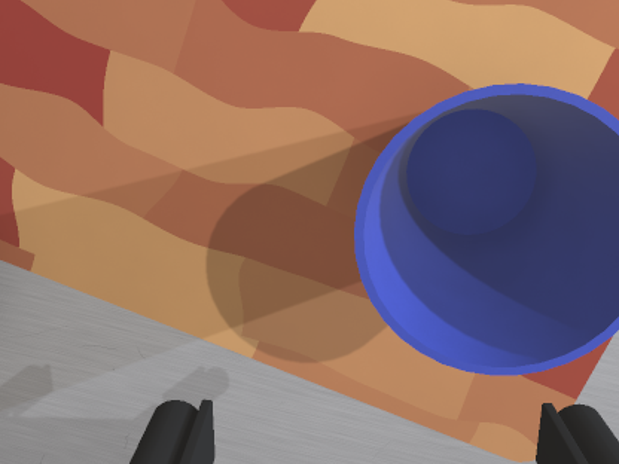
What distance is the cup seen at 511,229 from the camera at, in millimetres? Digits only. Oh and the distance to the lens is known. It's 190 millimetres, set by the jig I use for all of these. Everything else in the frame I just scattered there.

190

